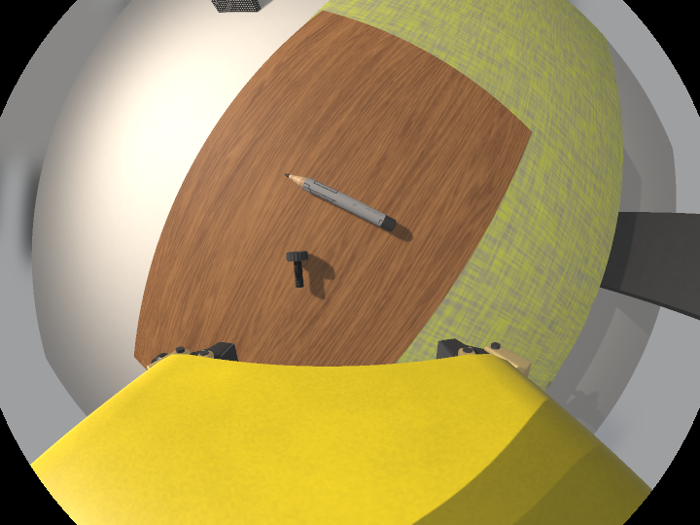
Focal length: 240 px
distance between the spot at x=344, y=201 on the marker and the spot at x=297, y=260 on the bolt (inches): 3
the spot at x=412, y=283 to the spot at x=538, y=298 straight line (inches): 8
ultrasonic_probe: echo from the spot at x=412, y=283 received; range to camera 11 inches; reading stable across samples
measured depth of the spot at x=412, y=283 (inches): 11
